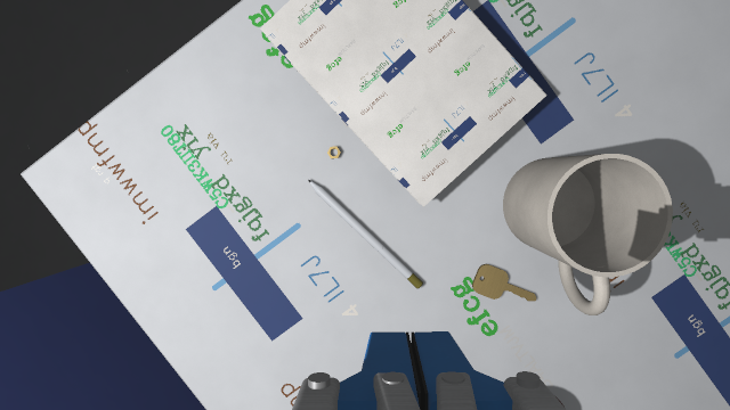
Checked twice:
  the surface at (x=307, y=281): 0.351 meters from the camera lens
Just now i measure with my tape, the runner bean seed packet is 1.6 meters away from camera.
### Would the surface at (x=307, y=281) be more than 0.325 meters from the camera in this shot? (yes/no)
Yes

